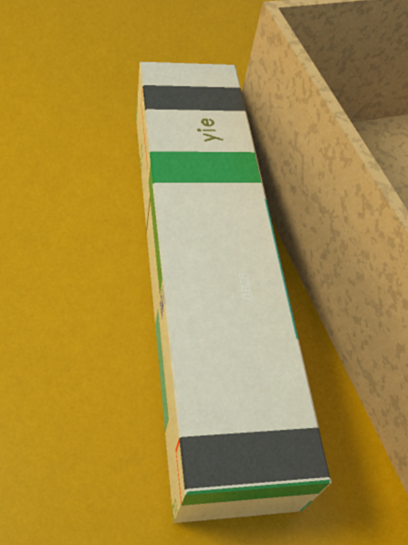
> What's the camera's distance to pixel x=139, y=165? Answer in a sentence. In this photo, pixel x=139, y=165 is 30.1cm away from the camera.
I'll go with the given 30.1cm.
